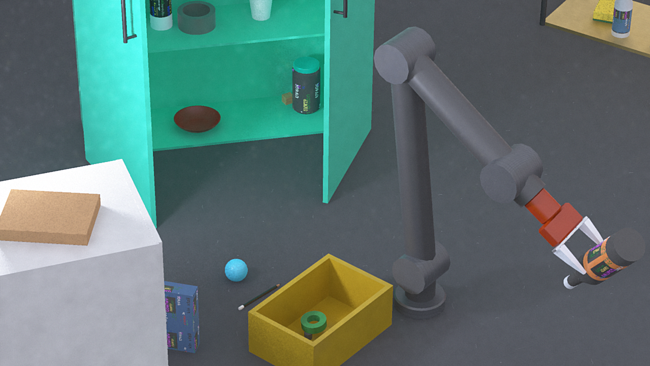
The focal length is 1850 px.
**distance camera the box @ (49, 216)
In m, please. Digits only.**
3.75

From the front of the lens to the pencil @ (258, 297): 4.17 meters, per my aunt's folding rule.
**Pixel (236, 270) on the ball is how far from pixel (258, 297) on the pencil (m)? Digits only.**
0.08

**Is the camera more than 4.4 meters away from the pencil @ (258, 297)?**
No

